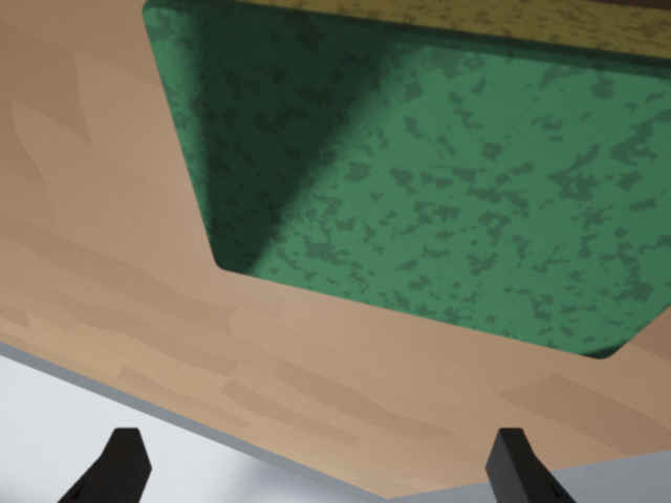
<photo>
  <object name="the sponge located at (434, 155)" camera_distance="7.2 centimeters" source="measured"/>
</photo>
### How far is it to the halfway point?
It works out to 3.6 centimeters.

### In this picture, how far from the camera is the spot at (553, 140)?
Depth: 6.5 centimeters.

